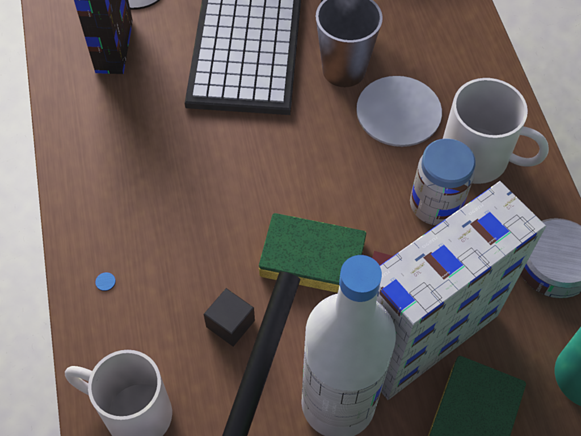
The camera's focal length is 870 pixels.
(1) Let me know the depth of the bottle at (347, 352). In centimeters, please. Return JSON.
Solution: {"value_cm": 69.7}
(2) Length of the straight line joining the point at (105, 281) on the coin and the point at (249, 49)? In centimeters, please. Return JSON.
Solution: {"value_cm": 35.3}
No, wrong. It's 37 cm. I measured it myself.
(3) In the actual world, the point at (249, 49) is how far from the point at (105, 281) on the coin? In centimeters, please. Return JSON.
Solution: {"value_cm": 37}
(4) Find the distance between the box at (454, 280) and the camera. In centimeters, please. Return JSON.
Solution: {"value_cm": 77.5}
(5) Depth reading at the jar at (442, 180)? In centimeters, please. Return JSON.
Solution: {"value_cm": 95.9}
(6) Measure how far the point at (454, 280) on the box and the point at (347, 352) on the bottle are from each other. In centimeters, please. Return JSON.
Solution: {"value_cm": 12.2}
